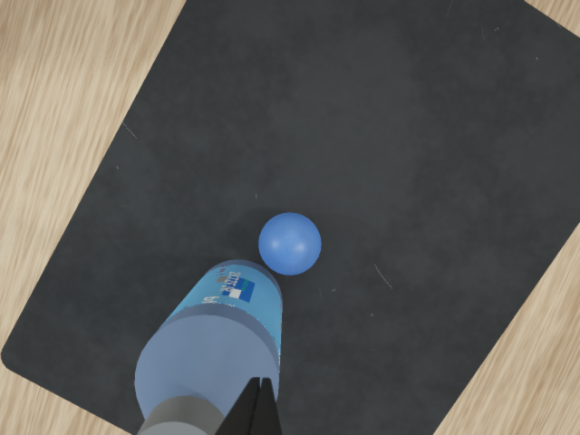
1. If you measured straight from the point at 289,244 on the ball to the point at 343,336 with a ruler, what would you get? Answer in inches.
Close to 3.7 inches.
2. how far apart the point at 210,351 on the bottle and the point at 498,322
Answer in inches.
My estimate is 8.5 inches.
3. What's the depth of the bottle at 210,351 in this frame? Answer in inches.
The camera is 5.4 inches from the bottle at 210,351.
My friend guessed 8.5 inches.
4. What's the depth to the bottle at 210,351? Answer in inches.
5.4 inches.
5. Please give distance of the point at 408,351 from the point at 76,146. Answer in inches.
approx 10.7 inches
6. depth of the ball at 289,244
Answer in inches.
Its depth is about 8.2 inches.
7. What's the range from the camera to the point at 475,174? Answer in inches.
I'd estimate 9.6 inches.
